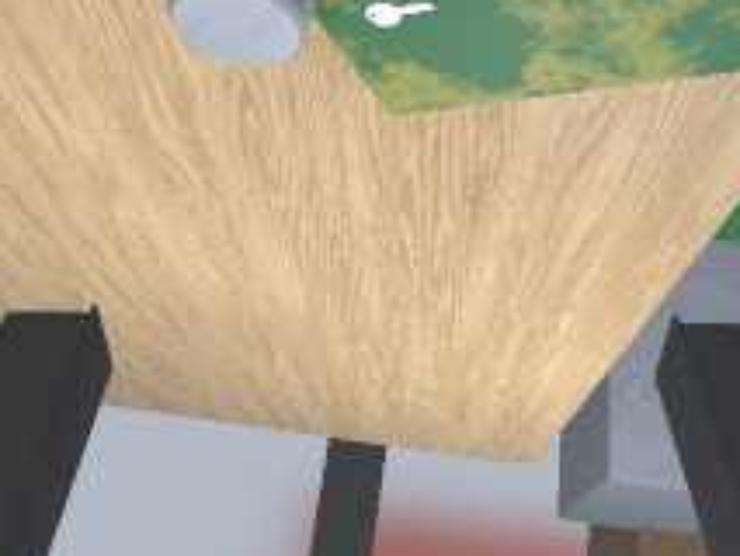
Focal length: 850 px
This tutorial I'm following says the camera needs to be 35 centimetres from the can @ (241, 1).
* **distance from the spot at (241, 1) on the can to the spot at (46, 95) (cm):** 27.8
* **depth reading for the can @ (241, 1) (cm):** 46.7
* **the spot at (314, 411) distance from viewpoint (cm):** 159.1
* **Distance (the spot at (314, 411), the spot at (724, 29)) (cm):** 121.4
